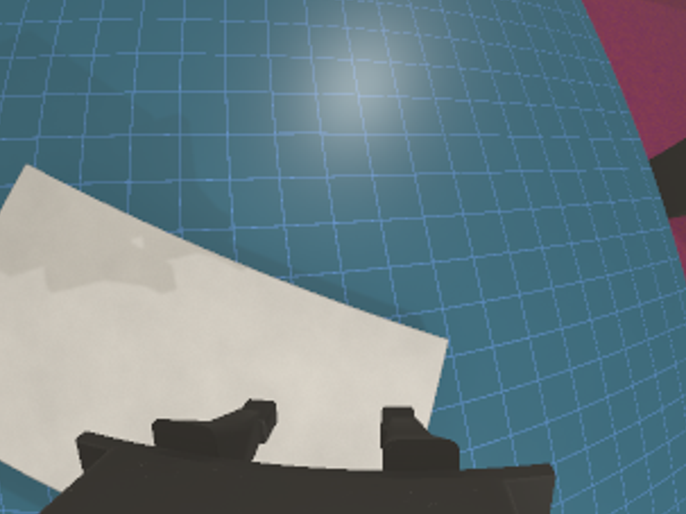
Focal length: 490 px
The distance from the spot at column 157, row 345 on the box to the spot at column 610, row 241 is 30 cm.
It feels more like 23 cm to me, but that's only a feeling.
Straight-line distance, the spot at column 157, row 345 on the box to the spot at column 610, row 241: 30 cm.
